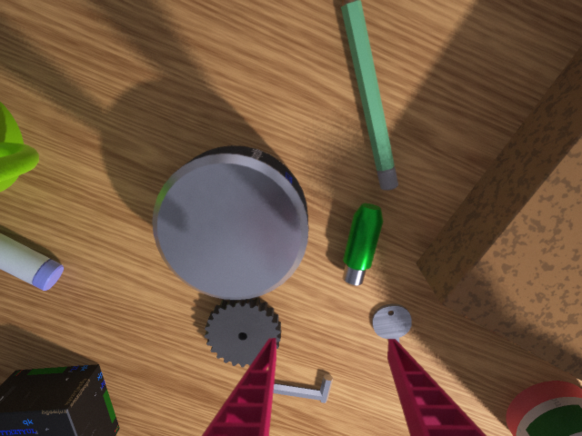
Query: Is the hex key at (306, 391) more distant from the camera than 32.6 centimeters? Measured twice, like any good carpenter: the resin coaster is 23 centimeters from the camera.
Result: No
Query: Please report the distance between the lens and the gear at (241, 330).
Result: 25.8 centimeters
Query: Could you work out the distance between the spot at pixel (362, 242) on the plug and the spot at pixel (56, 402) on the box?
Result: 21.8 centimeters
